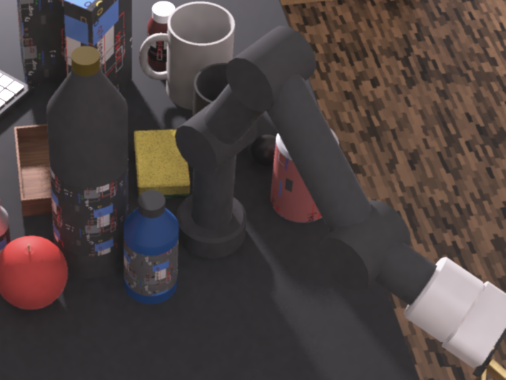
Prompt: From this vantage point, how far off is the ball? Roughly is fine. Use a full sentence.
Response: Seen from the camera, the ball lies at a depth of 1.8 meters.

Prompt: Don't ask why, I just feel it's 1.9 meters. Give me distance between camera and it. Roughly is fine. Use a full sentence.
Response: The ball sits 1.8 meters from the camera.

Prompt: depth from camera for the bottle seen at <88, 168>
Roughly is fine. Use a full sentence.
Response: The bottle seen at <88, 168> is at a depth of 1.5 meters.

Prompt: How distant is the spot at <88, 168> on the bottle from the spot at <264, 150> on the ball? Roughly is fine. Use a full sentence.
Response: The distance from the spot at <264, 150> on the ball to the spot at <88, 168> on the bottle is 0.3 meters.

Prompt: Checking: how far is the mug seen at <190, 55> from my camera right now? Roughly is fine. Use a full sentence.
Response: The range from the camera to the mug seen at <190, 55> is 1.8 meters.

